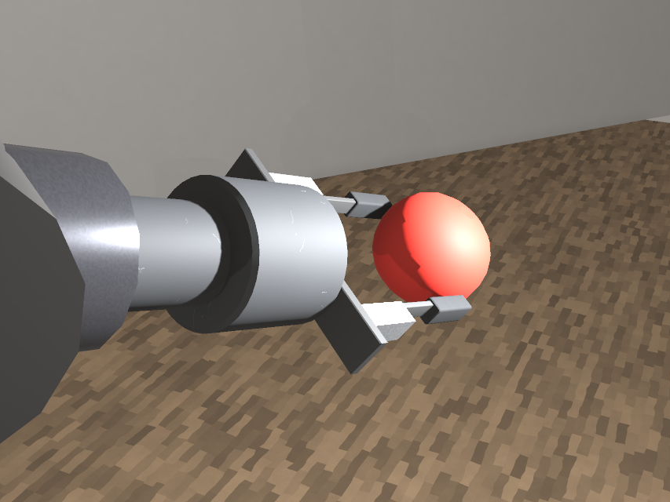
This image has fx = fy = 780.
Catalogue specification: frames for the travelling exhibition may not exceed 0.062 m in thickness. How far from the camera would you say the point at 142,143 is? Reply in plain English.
Relative to the camera, the point at 142,143 sits at a depth of 2.765 m.
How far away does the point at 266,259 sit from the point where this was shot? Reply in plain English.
The point at 266,259 sits 0.323 m from the camera.
